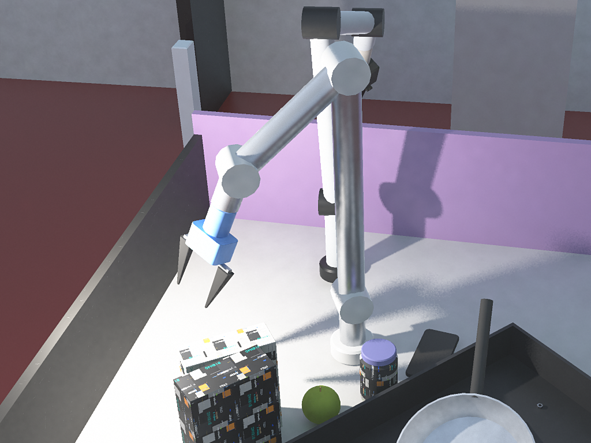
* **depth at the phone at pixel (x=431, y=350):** 6.5 feet.
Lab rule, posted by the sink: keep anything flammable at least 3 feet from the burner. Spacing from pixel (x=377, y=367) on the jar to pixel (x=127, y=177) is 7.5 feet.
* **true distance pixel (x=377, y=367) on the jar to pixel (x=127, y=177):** 7.5 feet.
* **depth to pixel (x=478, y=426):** 5.2 feet.
